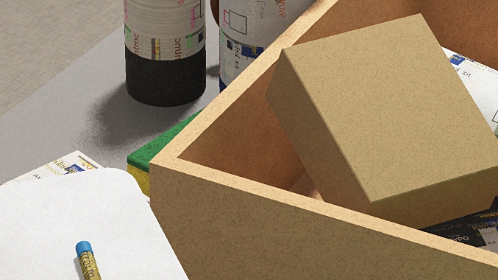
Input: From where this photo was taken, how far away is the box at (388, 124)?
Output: 1.66 m.
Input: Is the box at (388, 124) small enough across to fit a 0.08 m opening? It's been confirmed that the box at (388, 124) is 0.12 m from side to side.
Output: no
